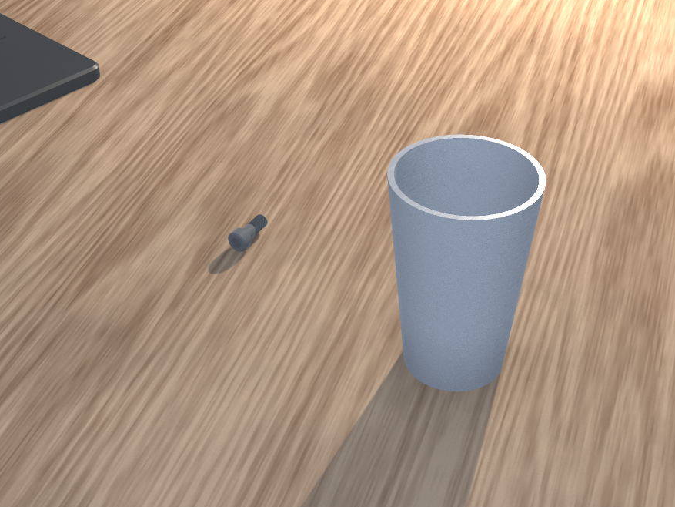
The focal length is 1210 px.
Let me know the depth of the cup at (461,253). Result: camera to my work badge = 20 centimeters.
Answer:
53 centimeters
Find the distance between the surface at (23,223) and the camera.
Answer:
70 centimeters
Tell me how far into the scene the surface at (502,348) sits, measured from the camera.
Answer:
58 centimeters
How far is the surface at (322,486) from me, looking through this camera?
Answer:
54 centimeters
